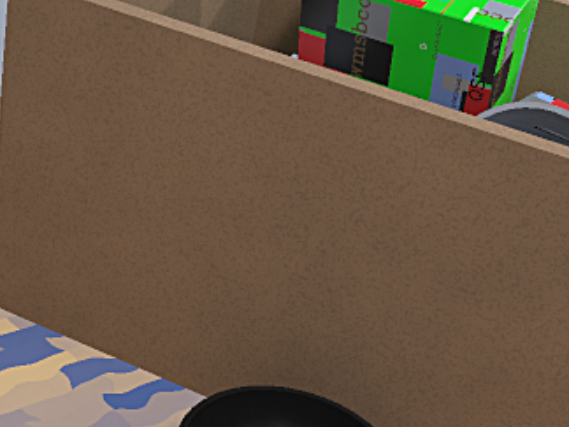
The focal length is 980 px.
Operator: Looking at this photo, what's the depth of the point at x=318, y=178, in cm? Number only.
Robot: 40.7
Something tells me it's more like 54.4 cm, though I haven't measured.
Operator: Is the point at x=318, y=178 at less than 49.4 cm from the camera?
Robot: yes
